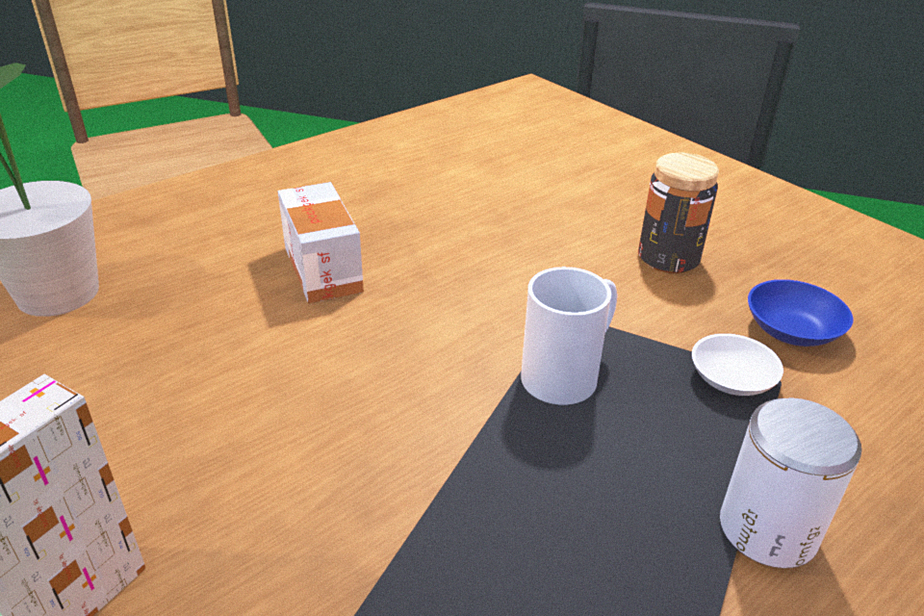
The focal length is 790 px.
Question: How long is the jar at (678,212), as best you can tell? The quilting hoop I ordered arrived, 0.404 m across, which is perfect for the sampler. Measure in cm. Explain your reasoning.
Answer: Depth ~ 88.6 cm
Edges: (666, 271), (690, 153)
Apparent span = sqrt((690 - 666)**2 + (271 - 153)**2) = 120 px
Real span = depth * apparent span / focal length = 88.6 * 120 / 790 = 13.5 cm
